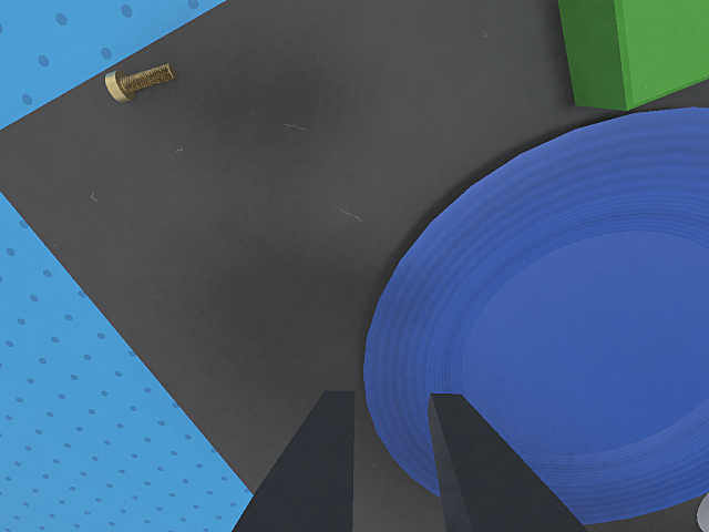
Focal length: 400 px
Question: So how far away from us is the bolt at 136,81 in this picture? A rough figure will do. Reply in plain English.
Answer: Around 16 cm.

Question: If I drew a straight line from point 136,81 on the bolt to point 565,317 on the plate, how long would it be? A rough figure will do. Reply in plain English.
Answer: About 23 cm.

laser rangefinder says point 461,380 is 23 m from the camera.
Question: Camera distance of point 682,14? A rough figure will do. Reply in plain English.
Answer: I'd say 12 cm.

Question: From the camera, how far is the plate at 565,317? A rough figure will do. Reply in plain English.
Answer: 21 cm from the camera.

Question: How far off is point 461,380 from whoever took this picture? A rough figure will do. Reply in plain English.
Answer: It looks closer to 23 cm, so I'd double-check that 23 m.

